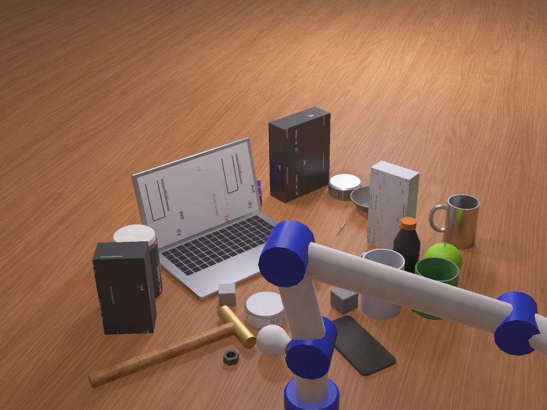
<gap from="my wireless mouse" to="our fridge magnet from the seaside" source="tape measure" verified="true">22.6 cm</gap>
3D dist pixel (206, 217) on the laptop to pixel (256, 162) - 39.9 cm.
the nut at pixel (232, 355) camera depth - 132.1 cm.
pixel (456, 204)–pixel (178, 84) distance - 129 cm.
